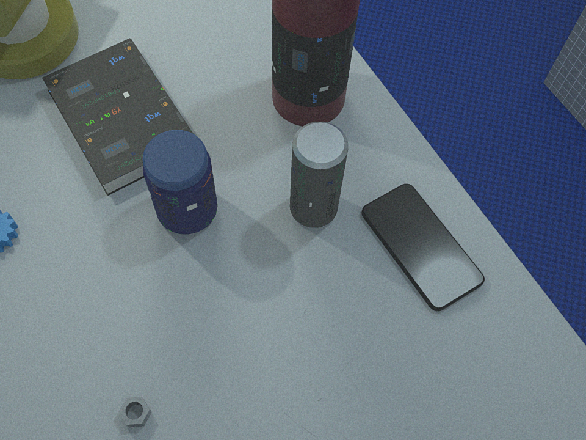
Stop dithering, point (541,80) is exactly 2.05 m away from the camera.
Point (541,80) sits 2.05 m from the camera.
